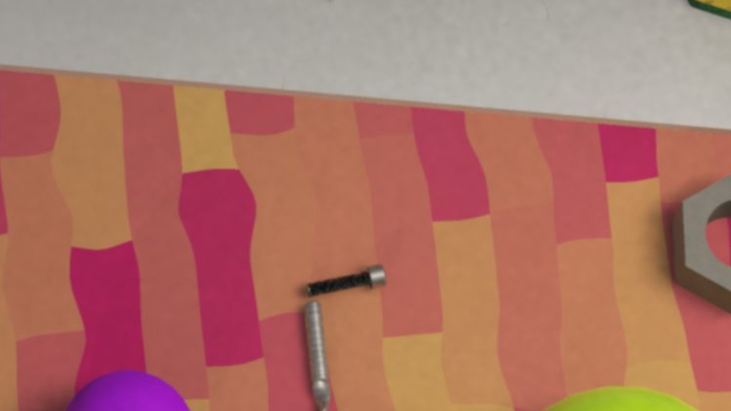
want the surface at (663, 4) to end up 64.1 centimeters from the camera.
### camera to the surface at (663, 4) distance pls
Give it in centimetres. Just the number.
117

